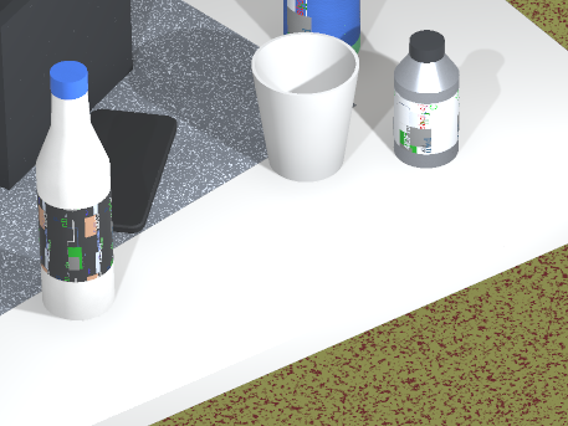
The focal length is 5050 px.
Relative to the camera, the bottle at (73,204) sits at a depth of 13.3 ft.
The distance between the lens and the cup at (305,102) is 13.8 ft.
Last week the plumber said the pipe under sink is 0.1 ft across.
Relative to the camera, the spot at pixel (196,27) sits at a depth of 14.7 ft.
